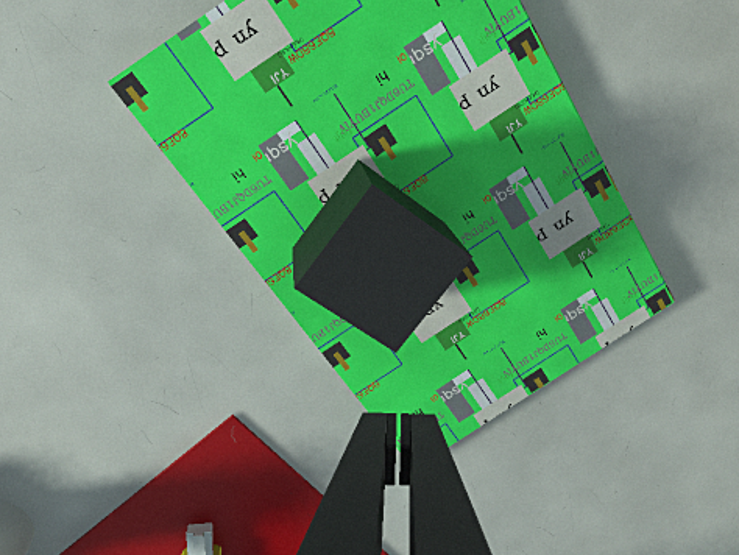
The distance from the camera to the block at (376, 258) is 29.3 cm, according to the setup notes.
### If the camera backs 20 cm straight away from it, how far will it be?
49.3 cm.

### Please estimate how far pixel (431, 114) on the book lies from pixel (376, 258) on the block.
8.4 cm.

